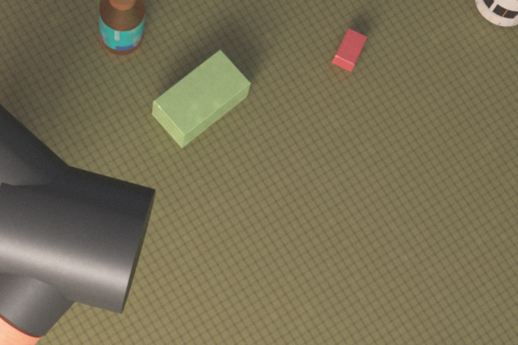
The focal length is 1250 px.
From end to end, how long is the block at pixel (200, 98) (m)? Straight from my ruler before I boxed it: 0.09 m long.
0.09 m

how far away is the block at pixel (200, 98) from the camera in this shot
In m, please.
1.17 m

